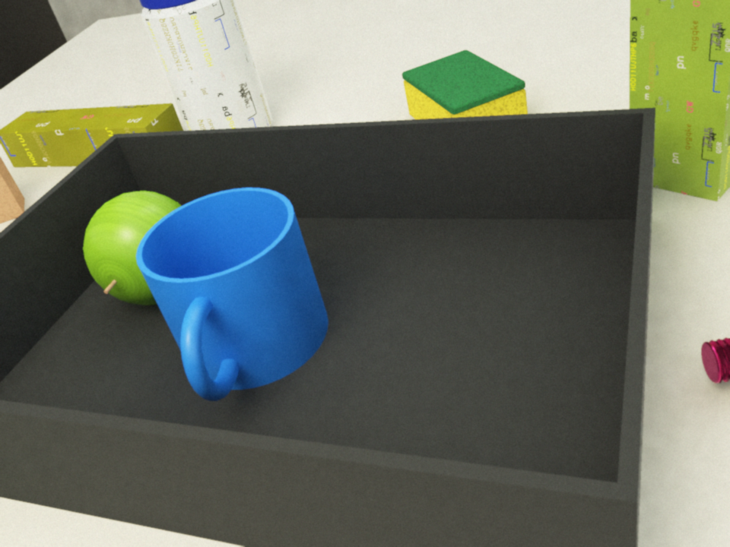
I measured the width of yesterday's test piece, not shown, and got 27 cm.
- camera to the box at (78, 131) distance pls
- Approximately 67.1 cm
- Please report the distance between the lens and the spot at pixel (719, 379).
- Approximately 32.1 cm
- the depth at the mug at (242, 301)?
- Approximately 36.3 cm
